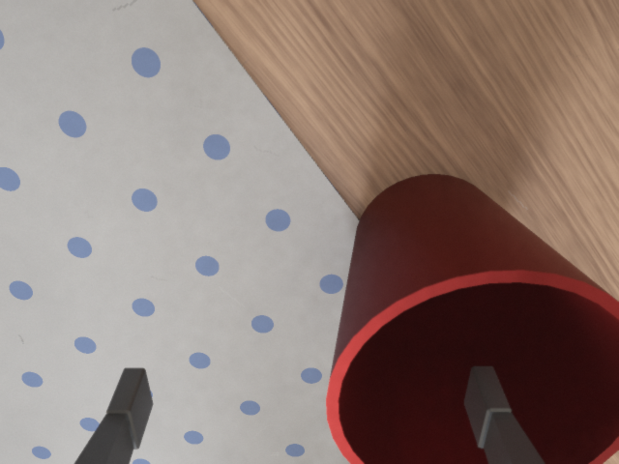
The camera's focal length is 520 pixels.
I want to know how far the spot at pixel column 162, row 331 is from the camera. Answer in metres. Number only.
0.222
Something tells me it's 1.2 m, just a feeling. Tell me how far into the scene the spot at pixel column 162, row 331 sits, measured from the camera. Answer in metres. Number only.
0.222
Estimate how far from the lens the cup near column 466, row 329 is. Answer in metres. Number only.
0.189
